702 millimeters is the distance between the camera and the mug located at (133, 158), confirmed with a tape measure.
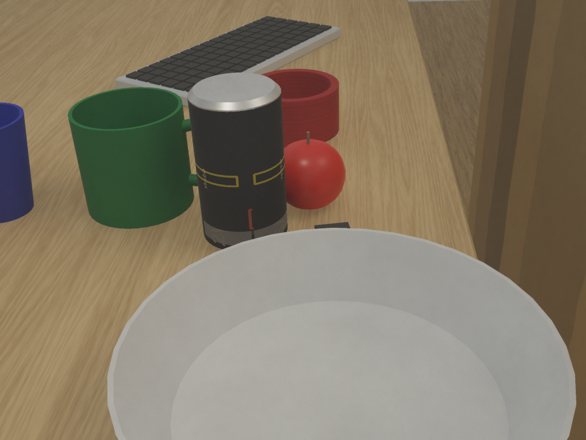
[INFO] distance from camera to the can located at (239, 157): 634 millimeters.
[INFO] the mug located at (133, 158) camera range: 702 millimeters.
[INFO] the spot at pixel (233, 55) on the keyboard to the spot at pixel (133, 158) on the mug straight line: 494 millimeters.
